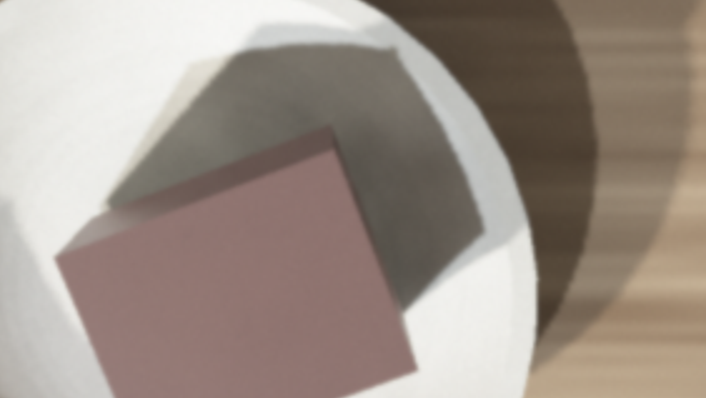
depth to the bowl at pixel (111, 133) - 17cm
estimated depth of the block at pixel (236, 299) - 15cm
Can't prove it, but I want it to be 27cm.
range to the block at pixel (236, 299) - 15cm
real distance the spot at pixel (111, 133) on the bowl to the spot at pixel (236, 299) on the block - 4cm
